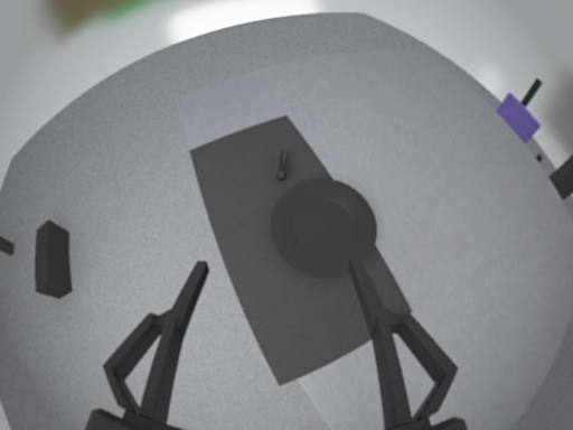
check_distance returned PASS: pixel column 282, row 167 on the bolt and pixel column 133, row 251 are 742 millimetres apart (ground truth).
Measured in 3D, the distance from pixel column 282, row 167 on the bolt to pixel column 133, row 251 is 742 millimetres.
